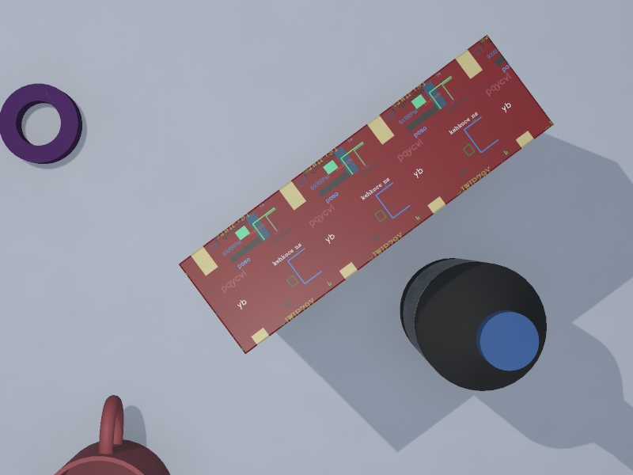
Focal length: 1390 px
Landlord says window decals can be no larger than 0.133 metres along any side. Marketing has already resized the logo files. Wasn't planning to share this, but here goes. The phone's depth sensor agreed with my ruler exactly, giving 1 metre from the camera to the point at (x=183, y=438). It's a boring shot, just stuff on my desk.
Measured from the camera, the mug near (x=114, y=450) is 0.948 metres away.
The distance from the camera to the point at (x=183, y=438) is 1 metre.
